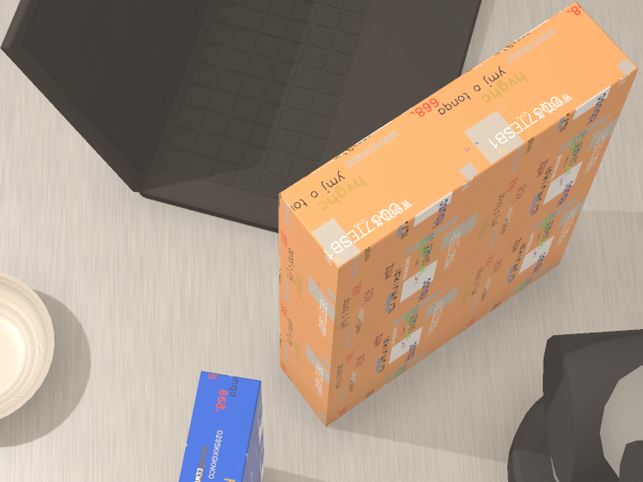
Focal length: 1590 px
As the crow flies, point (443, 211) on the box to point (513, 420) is 27.9 cm.
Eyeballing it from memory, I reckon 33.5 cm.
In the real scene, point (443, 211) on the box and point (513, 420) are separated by 27.9 cm, point to point.
